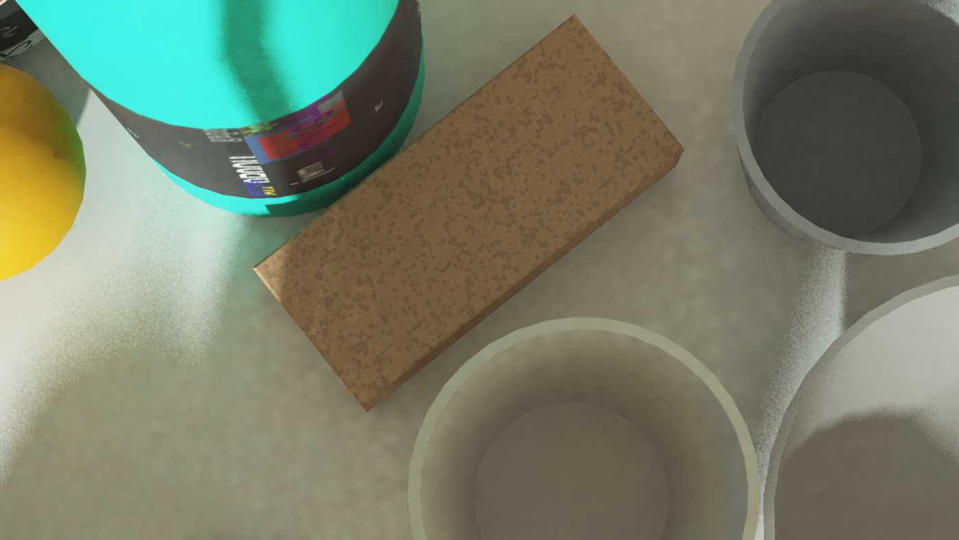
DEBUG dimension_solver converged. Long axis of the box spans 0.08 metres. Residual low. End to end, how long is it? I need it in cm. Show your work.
Physical size ≈ 8.0 cm (given)
Answer: 8.0 cm
